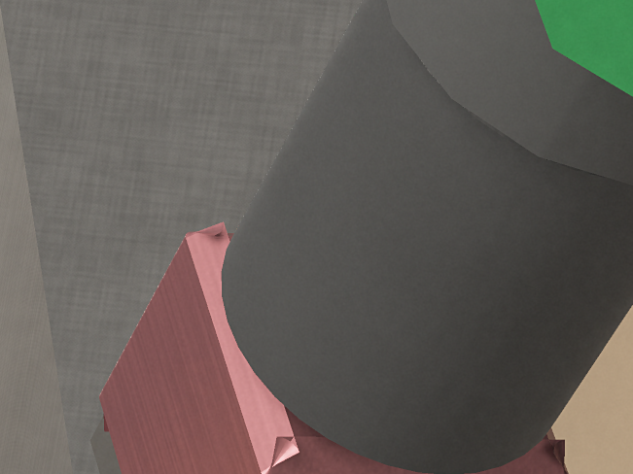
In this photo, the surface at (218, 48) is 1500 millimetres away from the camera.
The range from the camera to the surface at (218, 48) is 1500 millimetres.
